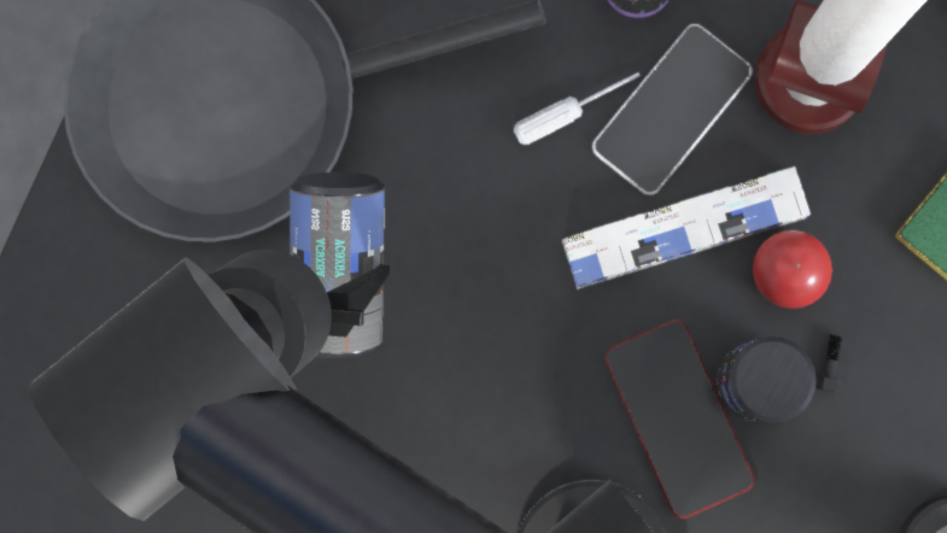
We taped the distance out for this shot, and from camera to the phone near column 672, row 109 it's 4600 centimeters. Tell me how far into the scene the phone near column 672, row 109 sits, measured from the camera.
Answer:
Roughly 155 centimeters. The 4600 centimeters figure must have the wrong number or unit.
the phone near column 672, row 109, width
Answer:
I'd put it at 7 centimeters.
